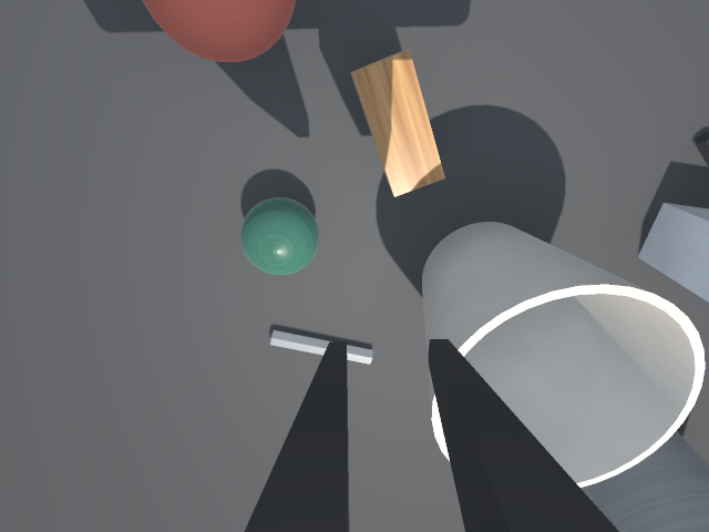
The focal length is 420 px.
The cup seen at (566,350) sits 7.4 inches from the camera.
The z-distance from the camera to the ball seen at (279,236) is 6.6 inches.
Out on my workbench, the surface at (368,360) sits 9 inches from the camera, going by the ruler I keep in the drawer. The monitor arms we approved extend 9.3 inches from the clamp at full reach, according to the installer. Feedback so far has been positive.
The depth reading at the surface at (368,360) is 9 inches.
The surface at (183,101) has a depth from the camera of 7 inches.
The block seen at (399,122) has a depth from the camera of 6.2 inches.
